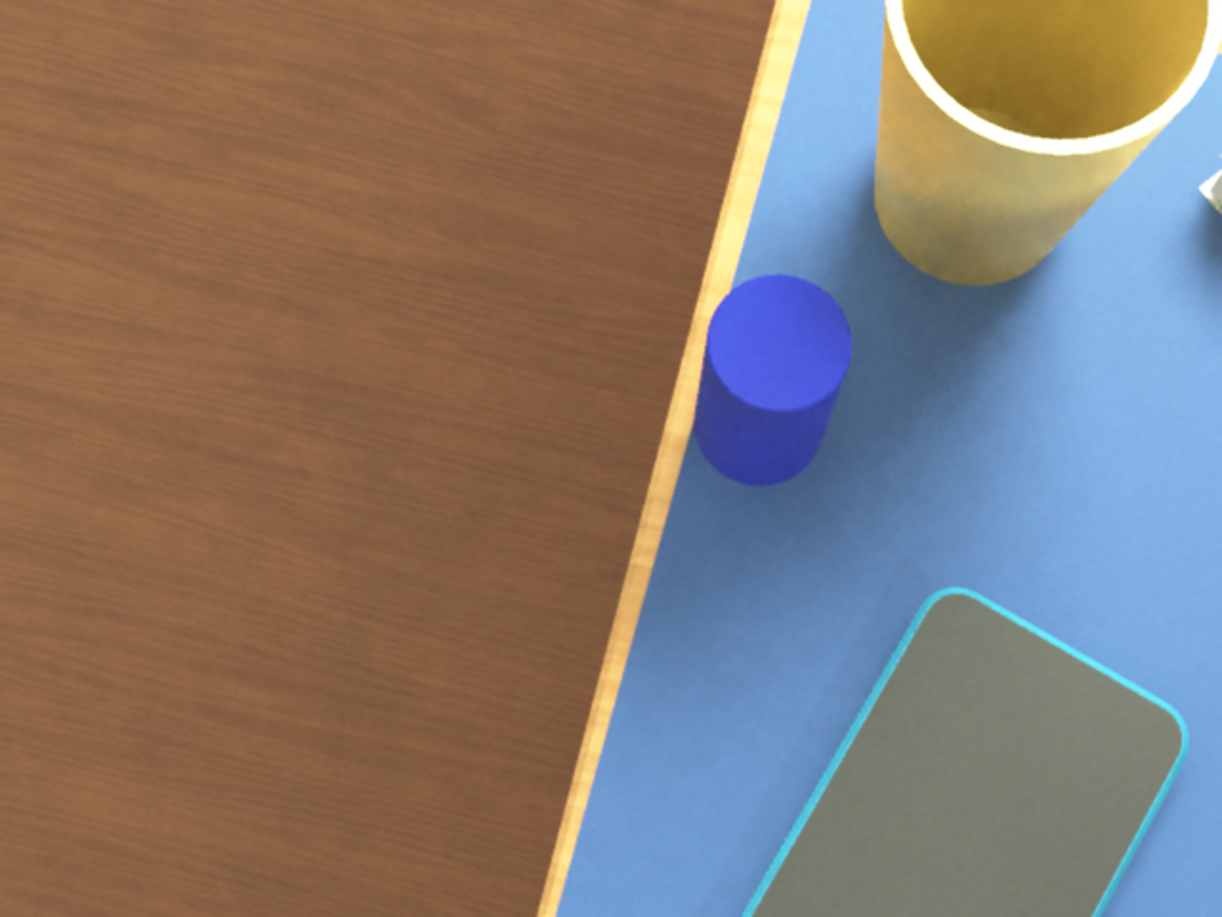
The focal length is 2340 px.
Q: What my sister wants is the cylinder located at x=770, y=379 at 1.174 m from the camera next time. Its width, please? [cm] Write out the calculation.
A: Depth ~ 54.2 cm
Endpoints: (703, 358), (836, 402)
Size in the image = sqrt((836 - 703)**2 + (402 - 358)**2) = 140 px
Physical size = depth * size in the image / focal length = 54.2 * 140 / 2340 = 3.2 cm
